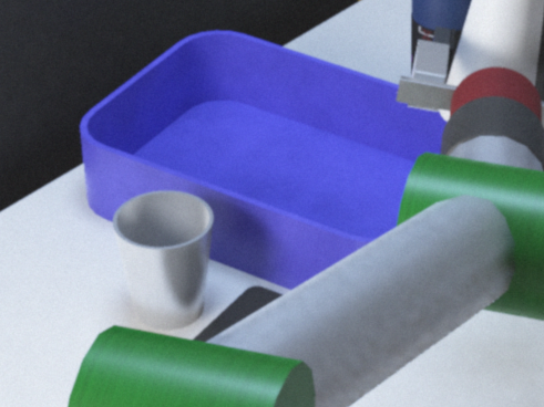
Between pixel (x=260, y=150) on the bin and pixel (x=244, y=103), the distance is 7.6 centimetres.
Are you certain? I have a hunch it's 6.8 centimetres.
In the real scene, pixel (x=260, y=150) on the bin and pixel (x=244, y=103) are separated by 7.6 centimetres, point to point.
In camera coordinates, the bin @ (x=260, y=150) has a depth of 198.4 centimetres.
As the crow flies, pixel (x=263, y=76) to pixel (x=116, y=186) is 20 centimetres.
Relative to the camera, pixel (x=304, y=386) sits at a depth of 108.4 centimetres.
